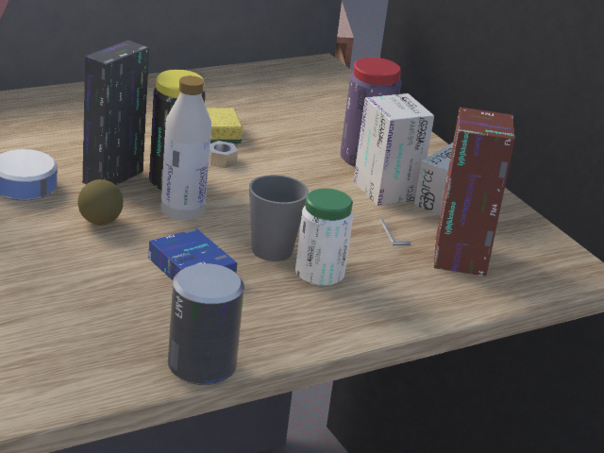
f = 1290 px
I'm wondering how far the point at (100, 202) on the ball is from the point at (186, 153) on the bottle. Estimated: 0.12 m.
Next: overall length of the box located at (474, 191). It's about 0.2 m long.
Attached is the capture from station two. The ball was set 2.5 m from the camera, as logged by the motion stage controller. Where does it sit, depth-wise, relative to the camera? The camera is 2.5 m from the ball.
